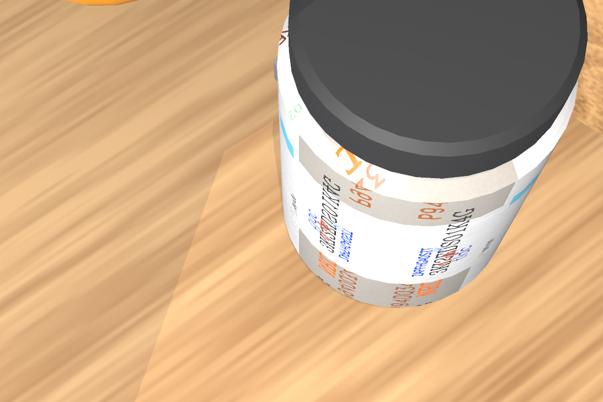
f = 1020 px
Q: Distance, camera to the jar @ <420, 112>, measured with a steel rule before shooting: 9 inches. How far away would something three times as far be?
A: 27 inches
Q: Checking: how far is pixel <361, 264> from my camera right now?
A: 11.8 inches
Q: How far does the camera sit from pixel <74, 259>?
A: 13.7 inches
